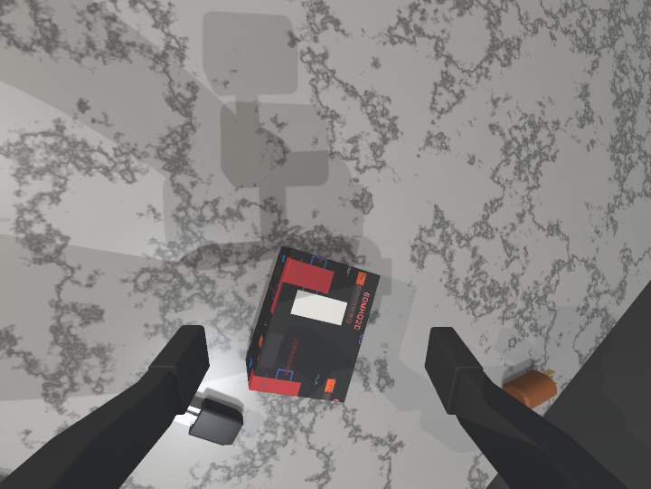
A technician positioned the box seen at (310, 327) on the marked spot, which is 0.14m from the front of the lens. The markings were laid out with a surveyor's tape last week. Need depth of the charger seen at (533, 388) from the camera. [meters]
Roughly 0.22m
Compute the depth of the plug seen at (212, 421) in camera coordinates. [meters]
Roughly 0.15m
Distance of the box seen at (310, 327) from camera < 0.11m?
Nope
